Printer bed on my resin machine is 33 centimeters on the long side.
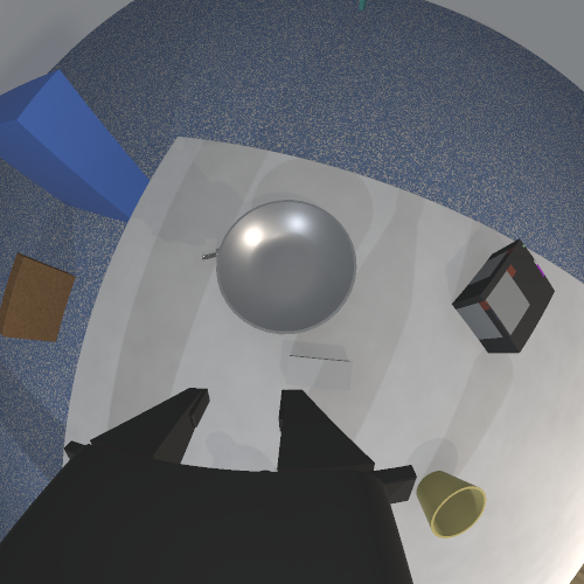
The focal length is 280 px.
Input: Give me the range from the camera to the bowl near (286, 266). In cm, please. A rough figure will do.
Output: 33
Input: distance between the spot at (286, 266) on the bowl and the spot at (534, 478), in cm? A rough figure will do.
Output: 53
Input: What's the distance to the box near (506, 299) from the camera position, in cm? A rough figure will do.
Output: 25
